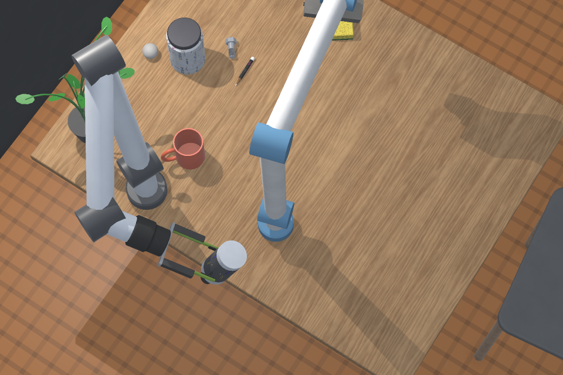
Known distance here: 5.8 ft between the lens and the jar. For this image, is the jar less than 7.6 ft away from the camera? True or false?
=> true
